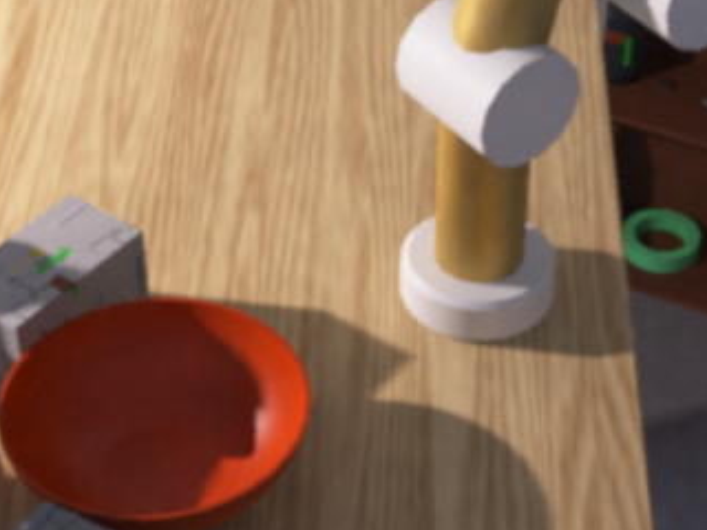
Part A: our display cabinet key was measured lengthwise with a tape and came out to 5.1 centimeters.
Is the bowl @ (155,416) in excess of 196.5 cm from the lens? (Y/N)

N

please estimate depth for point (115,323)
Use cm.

The distance between the lens and point (115,323) is 125.6 cm.

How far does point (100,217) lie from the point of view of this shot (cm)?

The camera depth at point (100,217) is 128.8 cm.

